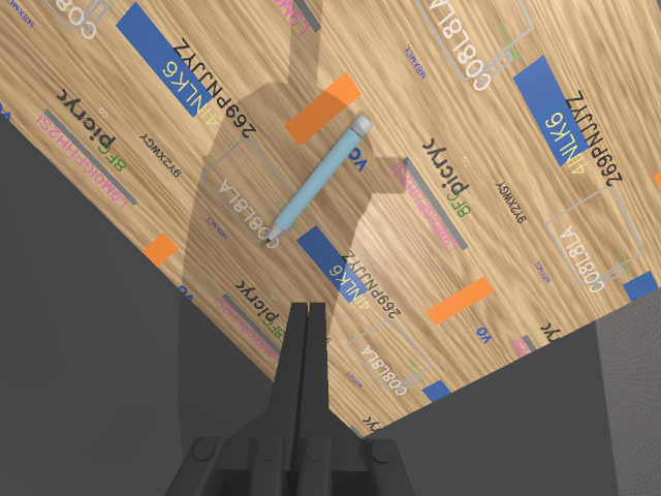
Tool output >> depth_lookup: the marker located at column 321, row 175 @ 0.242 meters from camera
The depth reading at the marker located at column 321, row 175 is 0.242 meters.
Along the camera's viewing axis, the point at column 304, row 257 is 0.281 meters out.
